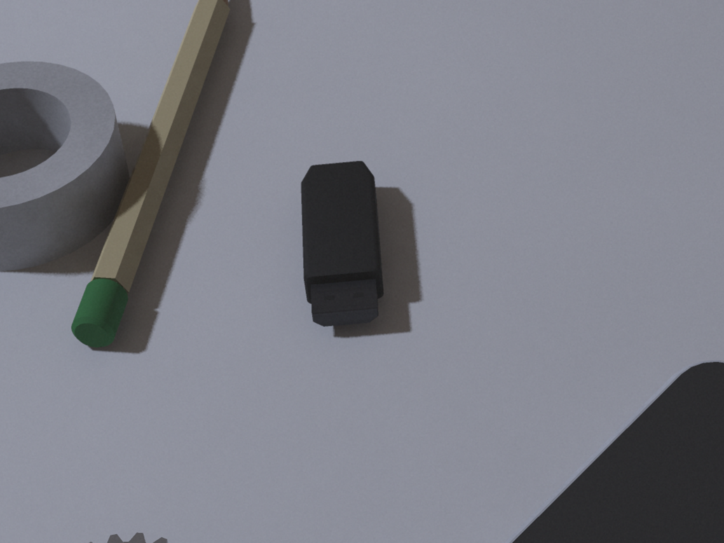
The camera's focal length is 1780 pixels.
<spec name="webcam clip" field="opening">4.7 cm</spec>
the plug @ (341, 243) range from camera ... 38.6 cm.
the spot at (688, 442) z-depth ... 34 cm.
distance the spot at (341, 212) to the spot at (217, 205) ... 3.5 cm.
